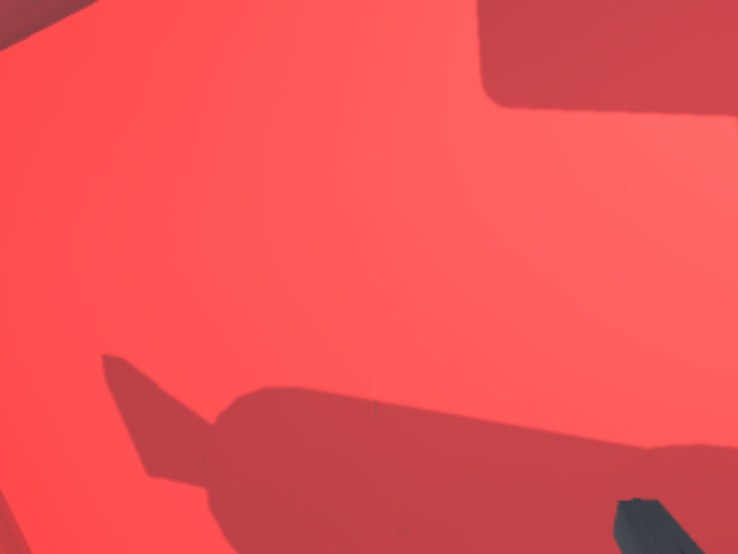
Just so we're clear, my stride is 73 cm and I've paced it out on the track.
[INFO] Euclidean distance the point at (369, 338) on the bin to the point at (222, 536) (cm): 5.8
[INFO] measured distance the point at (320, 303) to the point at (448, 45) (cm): 4.4
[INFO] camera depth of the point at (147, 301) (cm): 15.2
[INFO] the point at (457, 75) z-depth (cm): 11.7
